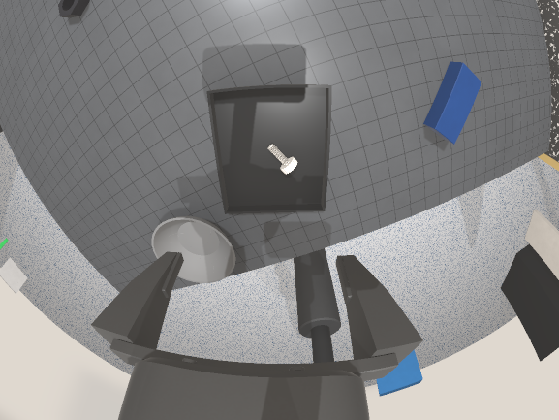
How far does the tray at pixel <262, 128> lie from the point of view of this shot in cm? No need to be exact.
23 cm
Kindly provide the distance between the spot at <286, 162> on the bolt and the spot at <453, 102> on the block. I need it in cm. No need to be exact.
21 cm
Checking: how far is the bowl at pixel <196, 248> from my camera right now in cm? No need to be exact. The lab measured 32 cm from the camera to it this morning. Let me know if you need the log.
32 cm
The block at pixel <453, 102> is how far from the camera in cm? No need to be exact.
19 cm
